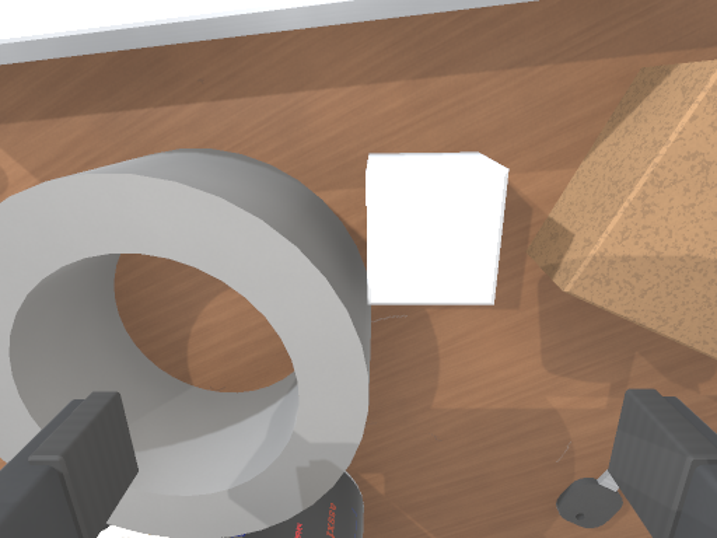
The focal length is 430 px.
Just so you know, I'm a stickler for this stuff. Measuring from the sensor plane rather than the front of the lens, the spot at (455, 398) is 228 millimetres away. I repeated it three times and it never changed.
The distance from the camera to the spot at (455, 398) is 228 millimetres.
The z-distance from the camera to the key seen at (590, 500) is 245 millimetres.
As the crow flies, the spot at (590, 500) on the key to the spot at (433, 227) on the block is 205 millimetres.
